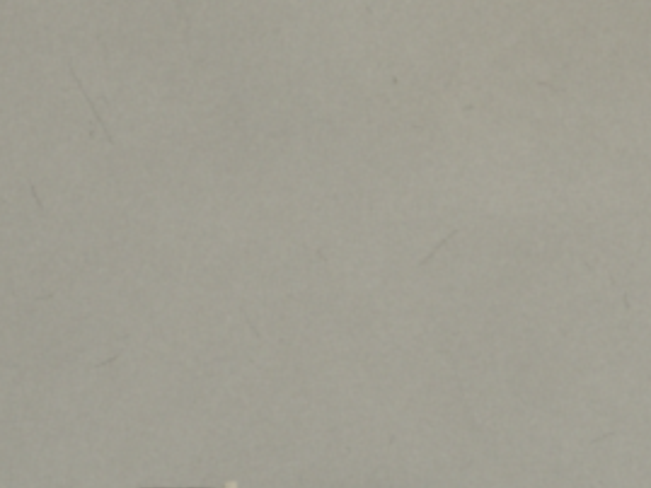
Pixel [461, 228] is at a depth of 250 mm.
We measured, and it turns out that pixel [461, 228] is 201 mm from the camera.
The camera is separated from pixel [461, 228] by 201 mm.
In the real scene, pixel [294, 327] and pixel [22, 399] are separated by 51 mm, point to point.
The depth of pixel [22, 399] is 227 mm.
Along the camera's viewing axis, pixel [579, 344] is 211 mm out.
